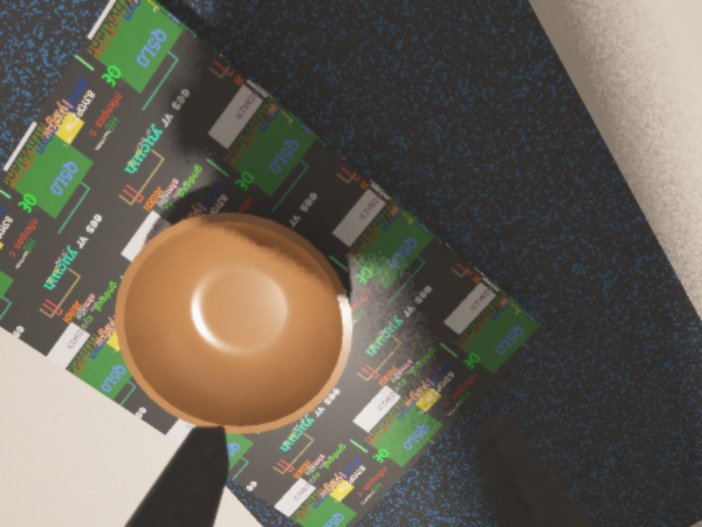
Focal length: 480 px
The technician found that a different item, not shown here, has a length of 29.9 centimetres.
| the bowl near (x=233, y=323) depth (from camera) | 18.4 centimetres |
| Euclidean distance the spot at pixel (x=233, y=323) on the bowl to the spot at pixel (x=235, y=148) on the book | 6.6 centimetres |
